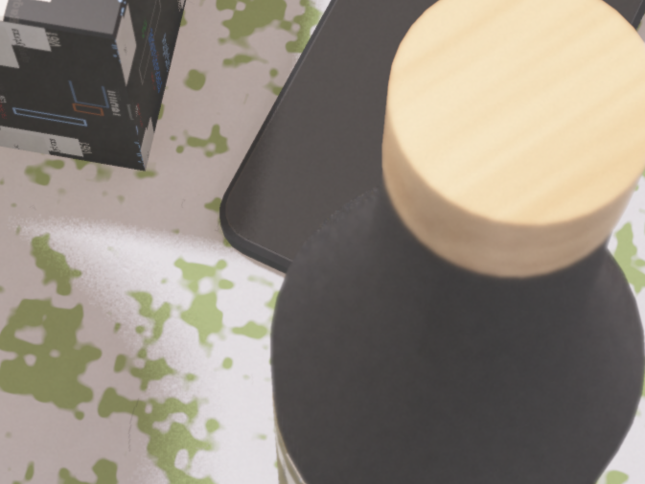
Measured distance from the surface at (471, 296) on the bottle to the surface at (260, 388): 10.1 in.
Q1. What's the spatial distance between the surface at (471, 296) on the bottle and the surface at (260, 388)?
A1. 10.1 in

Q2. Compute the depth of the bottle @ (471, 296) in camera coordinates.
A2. 10.1 in

